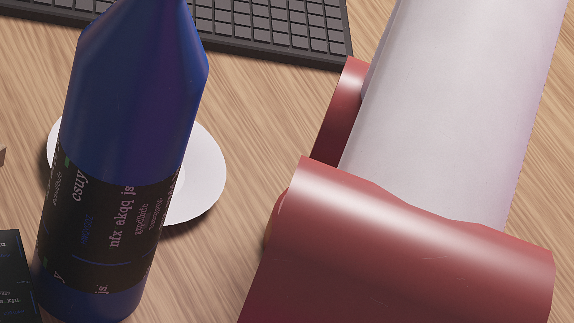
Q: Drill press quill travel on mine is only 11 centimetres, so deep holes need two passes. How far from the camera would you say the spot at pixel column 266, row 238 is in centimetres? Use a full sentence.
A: The range from the camera to the spot at pixel column 266, row 238 is 109 centimetres.
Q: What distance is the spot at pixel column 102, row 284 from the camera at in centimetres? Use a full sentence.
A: The z-distance from the camera to the spot at pixel column 102, row 284 is 97 centimetres.
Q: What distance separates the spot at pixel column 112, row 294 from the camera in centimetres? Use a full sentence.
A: The camera sees the spot at pixel column 112, row 294 at a depth of 98 centimetres.
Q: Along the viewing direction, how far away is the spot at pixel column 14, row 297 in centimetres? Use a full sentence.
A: Relative to the camera, the spot at pixel column 14, row 297 sits at a depth of 92 centimetres.
